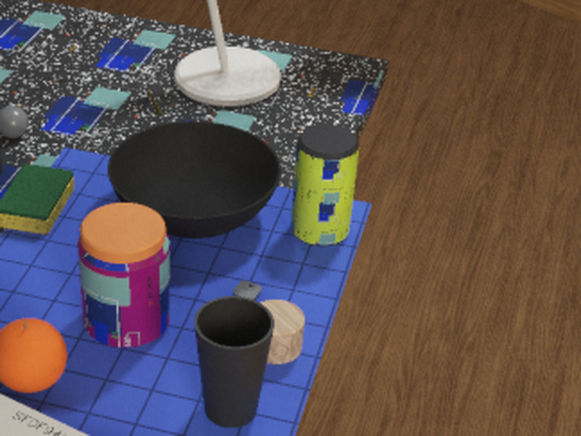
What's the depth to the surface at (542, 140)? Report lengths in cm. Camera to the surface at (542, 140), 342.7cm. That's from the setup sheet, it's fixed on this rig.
342.7cm

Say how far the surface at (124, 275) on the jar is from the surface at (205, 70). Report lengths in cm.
65.7cm

